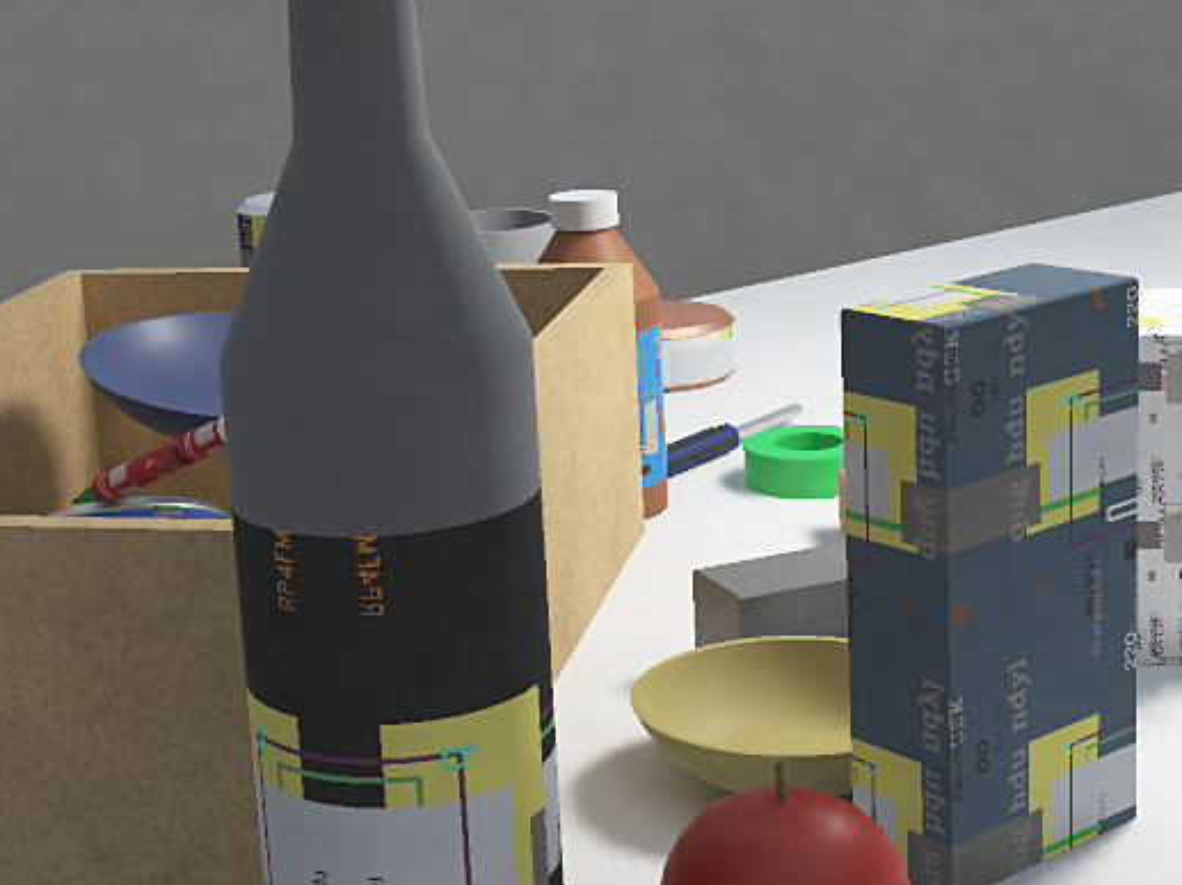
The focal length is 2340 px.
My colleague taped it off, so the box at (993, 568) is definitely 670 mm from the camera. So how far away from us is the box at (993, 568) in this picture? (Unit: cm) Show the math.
Depth = 67.0 cm (your figure)
There's nothing to calculate: the depth is 67.0 cm.
